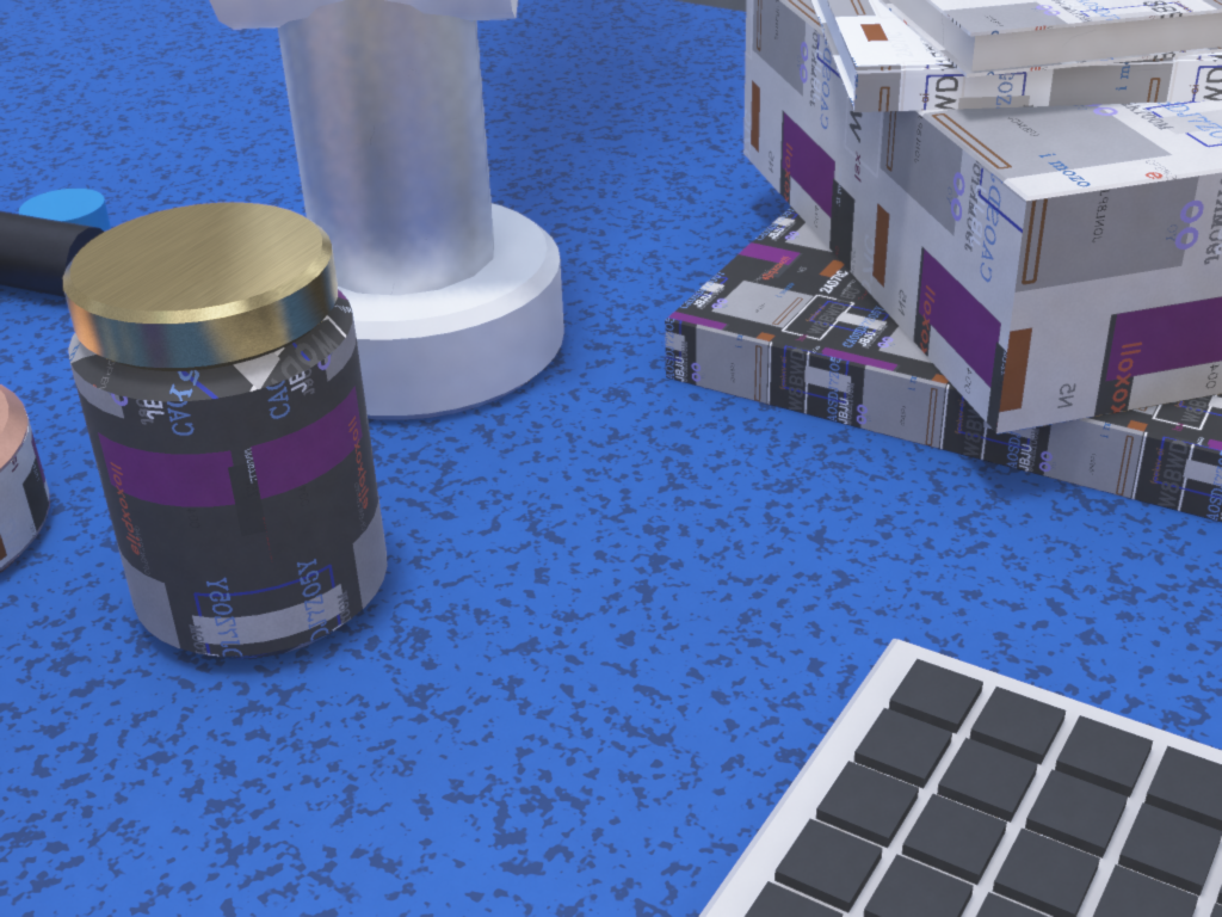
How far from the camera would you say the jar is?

About 342 millimeters.

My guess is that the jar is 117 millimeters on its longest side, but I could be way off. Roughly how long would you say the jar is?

About 112 millimeters.

